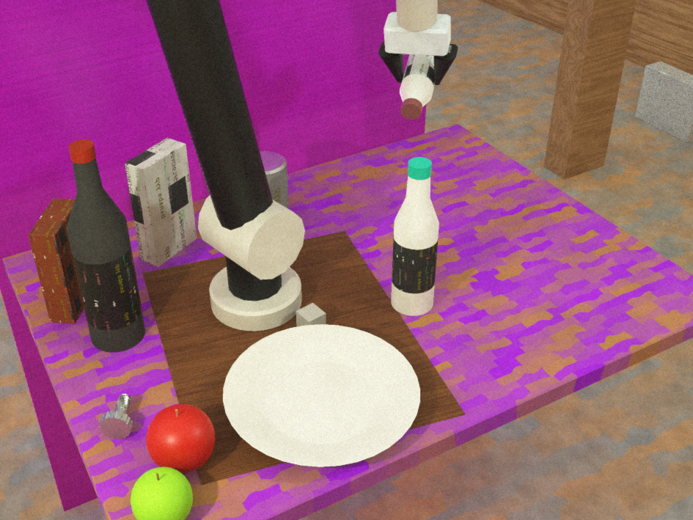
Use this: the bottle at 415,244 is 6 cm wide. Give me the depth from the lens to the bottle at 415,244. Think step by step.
Real span ≈ 6.0 cm (given)
Opposite edges: (394, 235), (437, 237)
Span in the image = √((437 − 394)² + (237 − 235)²) = 43 px
Focal length ≈ 850 px
Depth = focal length × real span / span in the image = 850 × 6.0 / 43 = 118.6 cm
